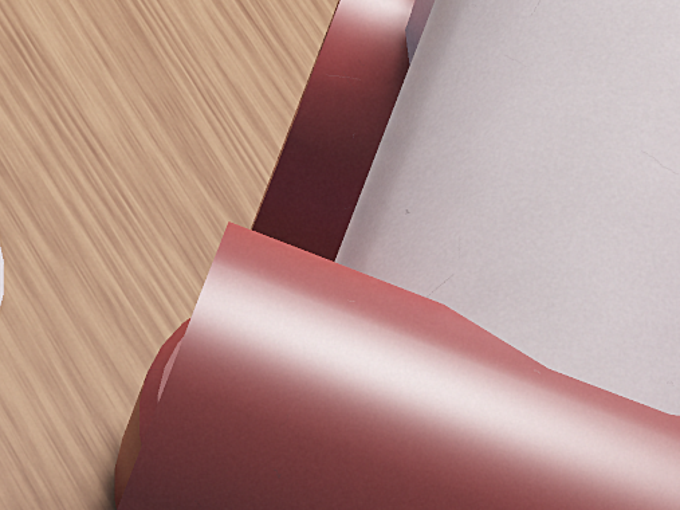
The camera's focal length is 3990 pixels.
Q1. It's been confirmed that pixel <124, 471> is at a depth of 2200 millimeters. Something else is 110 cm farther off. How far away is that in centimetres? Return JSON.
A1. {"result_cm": 330}

